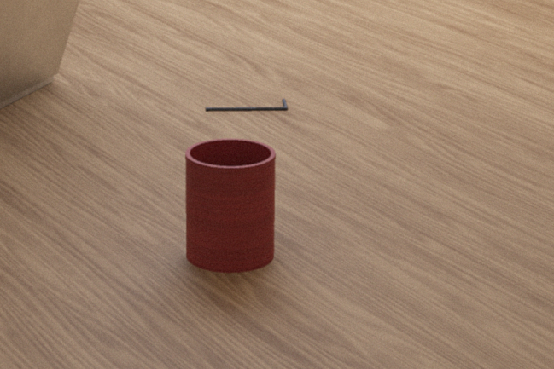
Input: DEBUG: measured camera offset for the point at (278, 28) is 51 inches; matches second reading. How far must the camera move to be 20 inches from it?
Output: 31 inches.
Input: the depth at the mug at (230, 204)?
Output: 32.3 inches.
